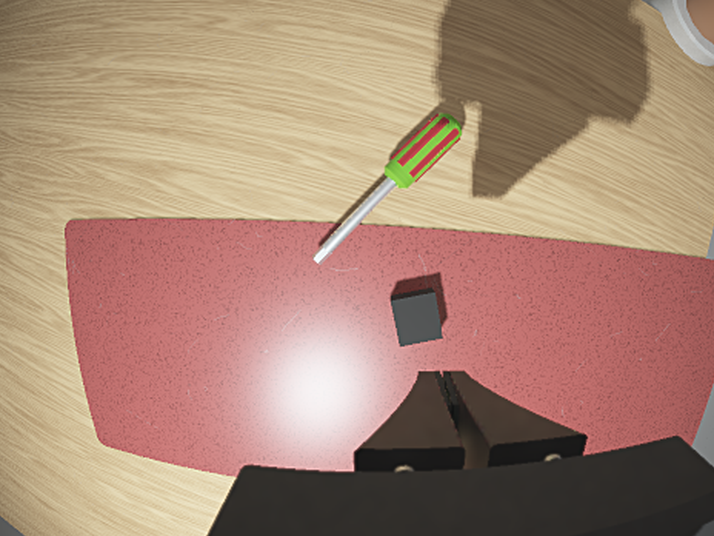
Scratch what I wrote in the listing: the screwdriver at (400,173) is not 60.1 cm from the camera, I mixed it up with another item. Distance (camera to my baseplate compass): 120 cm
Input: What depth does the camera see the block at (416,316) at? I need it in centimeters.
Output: 24.5 centimetres
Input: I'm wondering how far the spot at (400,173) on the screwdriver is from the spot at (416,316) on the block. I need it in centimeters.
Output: 9.2 centimetres
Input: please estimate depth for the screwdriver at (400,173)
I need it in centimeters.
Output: 22.8 centimetres
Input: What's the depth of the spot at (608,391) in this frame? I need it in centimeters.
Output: 26 centimetres
